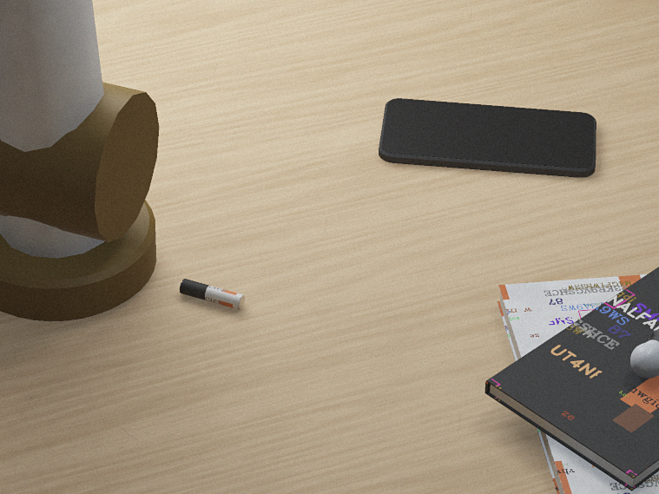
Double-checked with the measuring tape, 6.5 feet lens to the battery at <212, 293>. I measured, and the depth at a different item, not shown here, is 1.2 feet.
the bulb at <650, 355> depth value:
6.1 feet.
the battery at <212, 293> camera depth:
6.5 feet.
